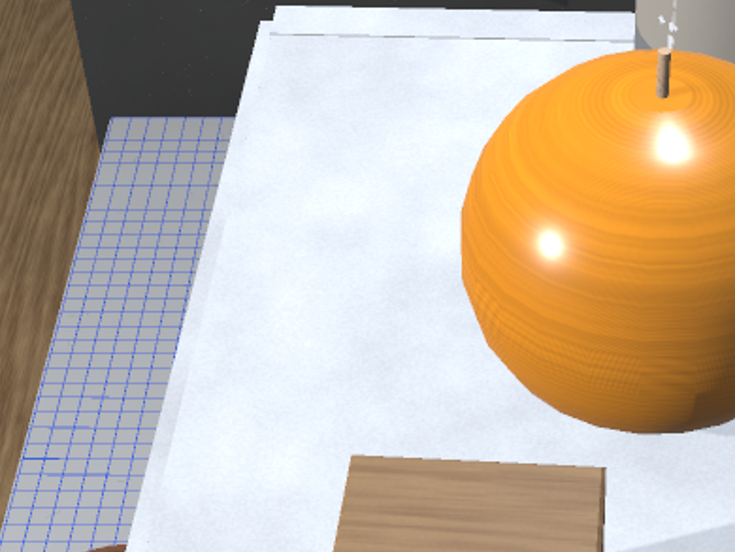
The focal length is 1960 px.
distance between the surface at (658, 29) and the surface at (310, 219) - 10 cm
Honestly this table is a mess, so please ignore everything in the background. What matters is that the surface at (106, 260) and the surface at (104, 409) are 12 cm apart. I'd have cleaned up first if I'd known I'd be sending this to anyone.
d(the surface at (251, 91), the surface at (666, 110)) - 17 cm
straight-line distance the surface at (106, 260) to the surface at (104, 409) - 12 cm
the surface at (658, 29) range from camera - 45 cm
